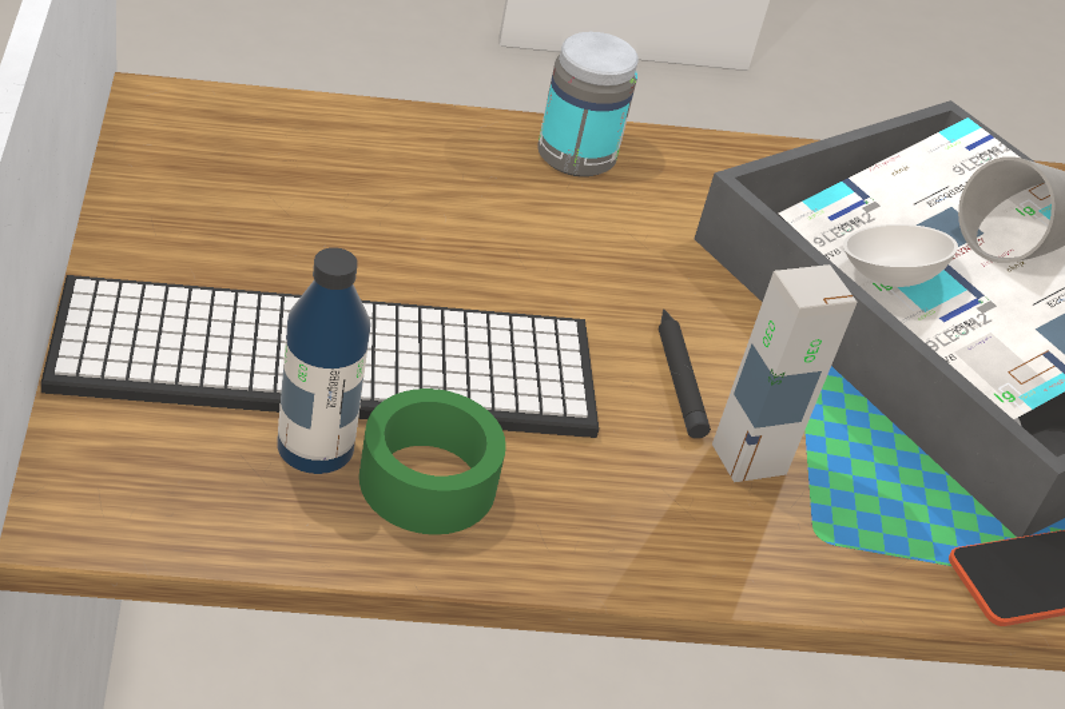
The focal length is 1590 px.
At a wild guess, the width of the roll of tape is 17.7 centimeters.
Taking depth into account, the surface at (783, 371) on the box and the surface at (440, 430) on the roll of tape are 25.9 centimeters apart.
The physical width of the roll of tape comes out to 10.1 centimeters.
